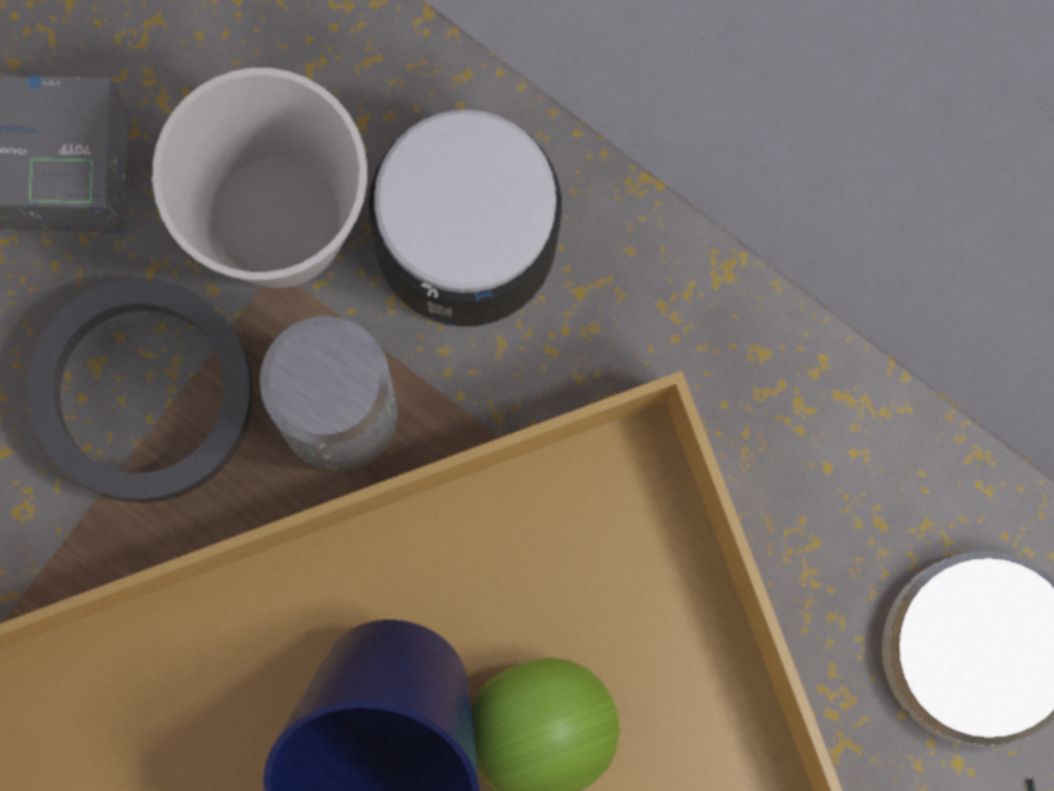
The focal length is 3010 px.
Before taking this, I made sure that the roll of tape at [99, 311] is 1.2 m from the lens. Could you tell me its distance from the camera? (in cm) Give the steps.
Distance from the camera = 120.0 cm (as stated)
No estimate is needed, so the answer is 120.0 cm.
